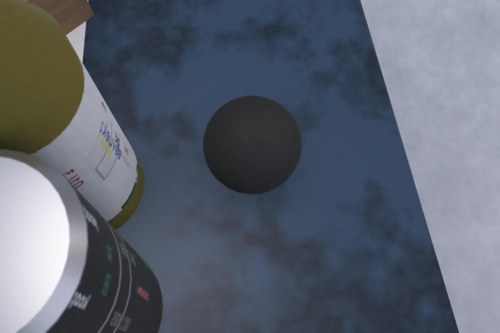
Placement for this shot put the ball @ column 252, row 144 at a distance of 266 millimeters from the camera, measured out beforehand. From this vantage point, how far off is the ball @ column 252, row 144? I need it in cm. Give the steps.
Depth ≈ 26.6 cm (from the question)
There's nothing to calculate: the depth is 26.6 cm.
